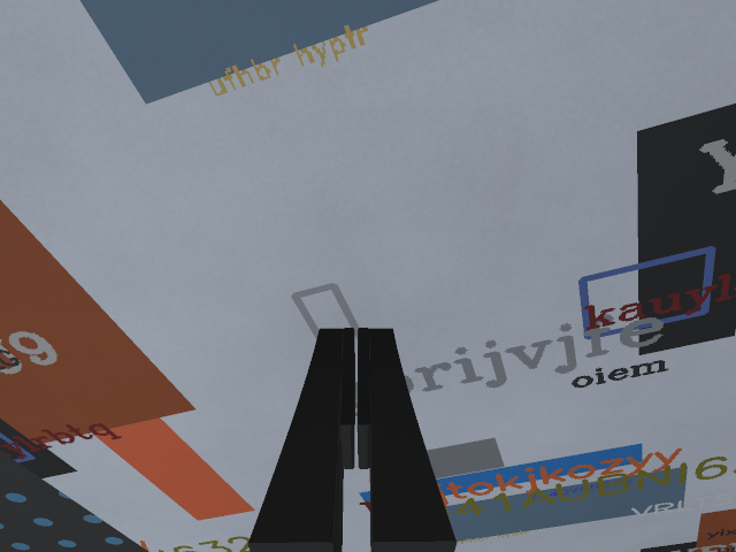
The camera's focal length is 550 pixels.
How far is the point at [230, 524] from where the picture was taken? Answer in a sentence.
It's roughly 17.7 centimetres from the lens.

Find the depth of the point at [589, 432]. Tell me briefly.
About 14.4 centimetres from the camera.

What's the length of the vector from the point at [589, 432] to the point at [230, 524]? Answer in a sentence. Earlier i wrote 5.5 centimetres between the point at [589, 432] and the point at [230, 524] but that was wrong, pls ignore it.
My estimate is 11.4 centimetres.

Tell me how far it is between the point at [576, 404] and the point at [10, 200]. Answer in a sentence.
I get 12.7 centimetres.

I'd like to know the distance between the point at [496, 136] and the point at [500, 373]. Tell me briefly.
About 6.1 centimetres apart.

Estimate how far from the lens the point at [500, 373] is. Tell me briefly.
Roughly 12.7 centimetres from the viewpoint.

